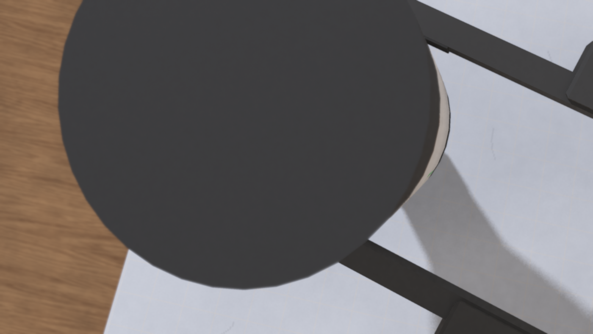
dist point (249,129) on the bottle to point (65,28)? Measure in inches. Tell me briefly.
Close to 49in.

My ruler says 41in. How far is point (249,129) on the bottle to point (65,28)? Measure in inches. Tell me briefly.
Straight line: 41in.

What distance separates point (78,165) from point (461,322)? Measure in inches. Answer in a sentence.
It comes to 4.3in.

